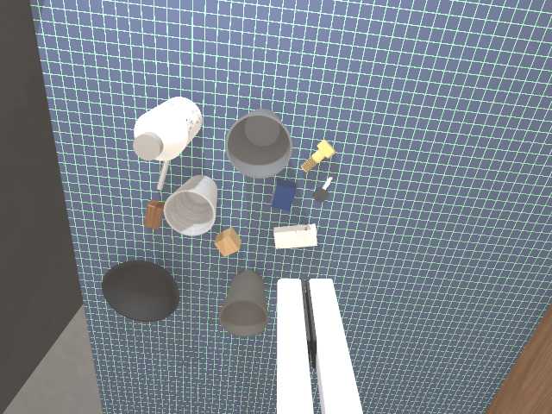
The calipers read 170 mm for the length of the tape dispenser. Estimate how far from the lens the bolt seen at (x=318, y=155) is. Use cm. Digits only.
52.7
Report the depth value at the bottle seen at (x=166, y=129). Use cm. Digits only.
40.6
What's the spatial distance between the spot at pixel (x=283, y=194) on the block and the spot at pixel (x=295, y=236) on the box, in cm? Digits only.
8.6
